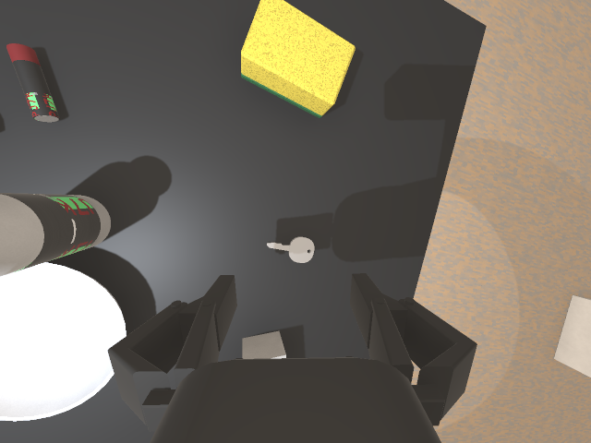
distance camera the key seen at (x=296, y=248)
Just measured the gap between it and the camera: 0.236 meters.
The distance from the camera to the key seen at (x=296, y=248) is 0.236 meters.
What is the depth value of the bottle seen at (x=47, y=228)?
The bottle seen at (x=47, y=228) is at a depth of 0.133 meters.
